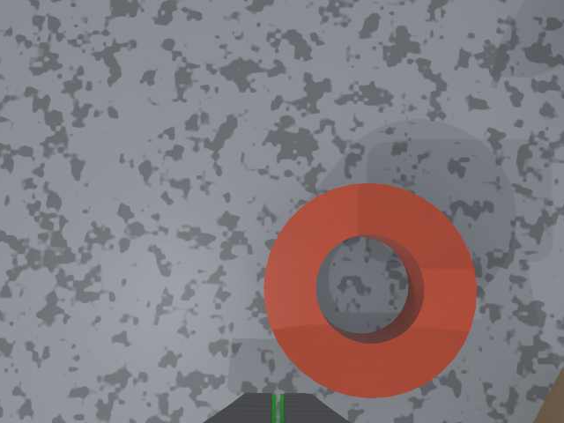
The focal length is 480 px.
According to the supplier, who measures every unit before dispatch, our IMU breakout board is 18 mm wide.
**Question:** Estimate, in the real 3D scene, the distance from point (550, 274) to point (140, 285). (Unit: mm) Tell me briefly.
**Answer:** That's roughly 137 mm.

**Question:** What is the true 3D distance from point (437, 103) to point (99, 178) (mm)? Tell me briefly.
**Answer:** Close to 119 mm.

